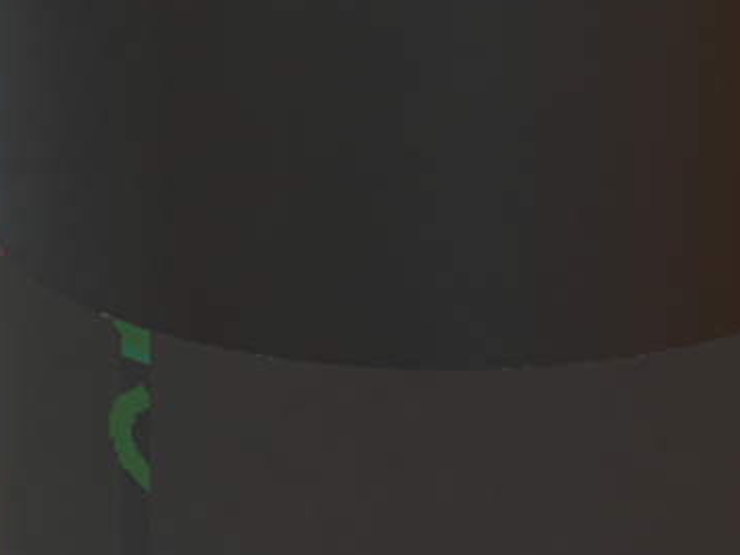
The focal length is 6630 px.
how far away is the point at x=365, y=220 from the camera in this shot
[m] It's 0.59 m away.
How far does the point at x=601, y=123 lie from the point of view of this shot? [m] I'd say 0.588 m.
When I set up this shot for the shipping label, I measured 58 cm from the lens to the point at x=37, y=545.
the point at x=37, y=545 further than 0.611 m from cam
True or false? false
